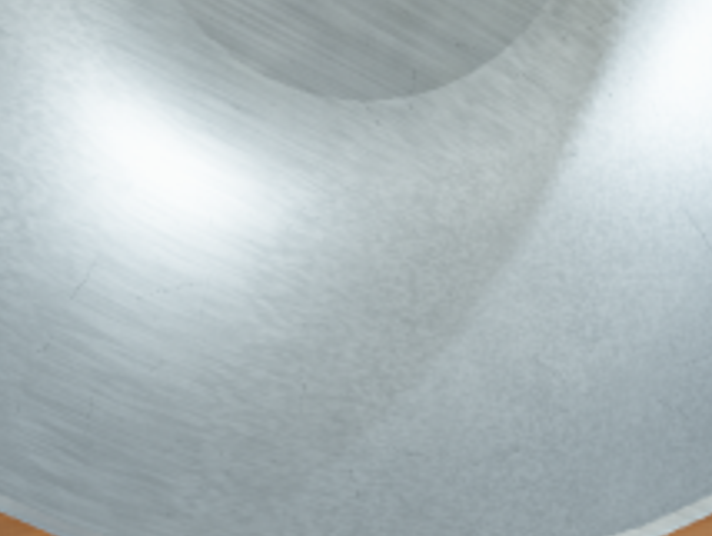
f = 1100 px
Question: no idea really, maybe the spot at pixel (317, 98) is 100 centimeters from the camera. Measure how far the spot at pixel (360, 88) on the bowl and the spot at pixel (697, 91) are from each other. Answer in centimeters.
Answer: approximately 5 cm

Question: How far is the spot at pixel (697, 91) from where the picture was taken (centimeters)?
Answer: approximately 15.4 cm

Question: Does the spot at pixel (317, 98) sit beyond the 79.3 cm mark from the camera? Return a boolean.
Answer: false

